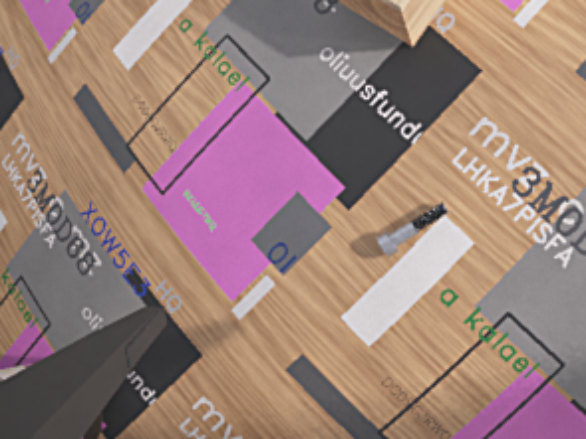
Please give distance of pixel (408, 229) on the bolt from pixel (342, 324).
Straight line: 46 millimetres.
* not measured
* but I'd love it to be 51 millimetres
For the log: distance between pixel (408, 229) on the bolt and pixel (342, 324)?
Straight line: 46 millimetres.
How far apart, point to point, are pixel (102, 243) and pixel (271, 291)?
~85 millimetres
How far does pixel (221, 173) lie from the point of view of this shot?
I'd estimate 224 millimetres.
